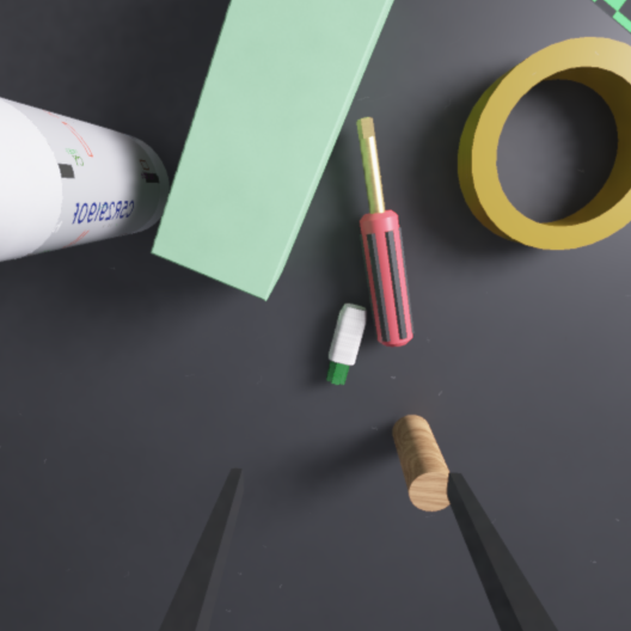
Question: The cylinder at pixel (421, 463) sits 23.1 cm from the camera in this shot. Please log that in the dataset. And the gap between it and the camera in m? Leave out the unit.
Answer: 0.231

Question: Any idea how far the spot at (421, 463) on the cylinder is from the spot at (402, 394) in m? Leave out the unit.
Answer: 0.052

